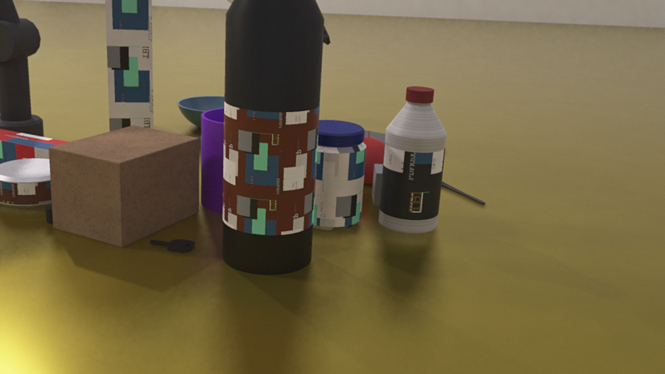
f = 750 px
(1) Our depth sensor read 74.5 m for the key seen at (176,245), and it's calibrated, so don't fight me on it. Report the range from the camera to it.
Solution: That 74.5 m doesn't fit this picture. I'd estimate 74.5 centimetres.
